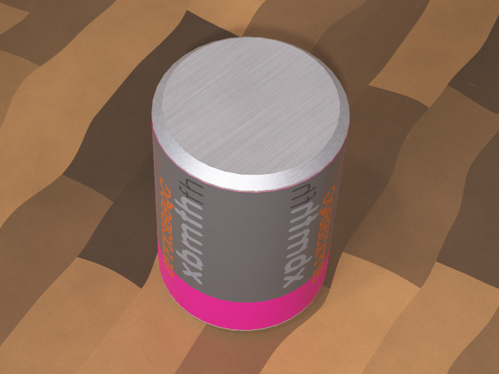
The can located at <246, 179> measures 7.1 cm across.
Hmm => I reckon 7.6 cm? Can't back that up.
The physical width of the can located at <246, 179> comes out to 7.1 cm.
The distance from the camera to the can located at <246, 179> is 45.7 cm.
